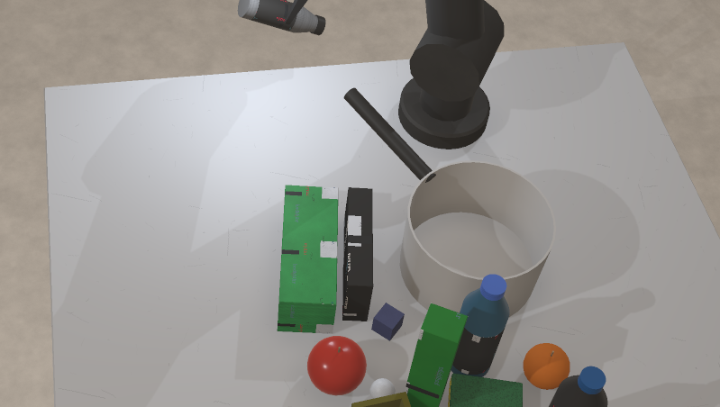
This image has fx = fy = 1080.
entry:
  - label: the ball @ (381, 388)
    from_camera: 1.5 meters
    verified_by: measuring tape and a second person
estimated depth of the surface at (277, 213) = 1.7 meters
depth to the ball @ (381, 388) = 1.5 meters
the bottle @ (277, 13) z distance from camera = 1.8 meters
